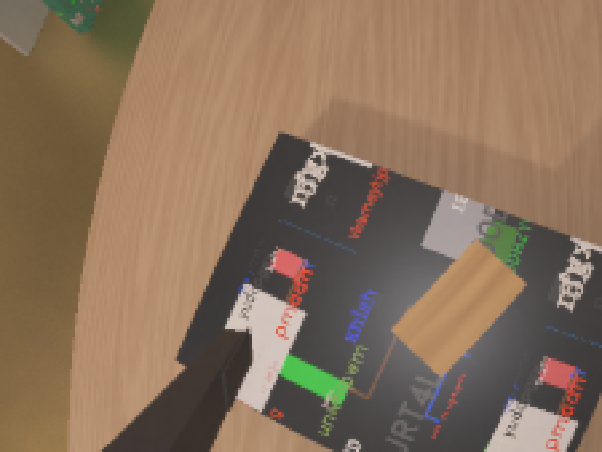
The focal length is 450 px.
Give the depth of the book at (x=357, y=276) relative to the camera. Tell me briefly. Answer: Around 225 mm.
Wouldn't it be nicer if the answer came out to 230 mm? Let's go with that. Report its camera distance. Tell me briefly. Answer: I'd estimate 225 mm.
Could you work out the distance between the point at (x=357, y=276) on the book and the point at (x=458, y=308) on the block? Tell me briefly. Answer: I get 66 mm.
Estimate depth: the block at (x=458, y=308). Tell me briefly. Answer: Around 168 mm.
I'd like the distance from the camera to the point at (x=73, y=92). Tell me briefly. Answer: 1341 mm.
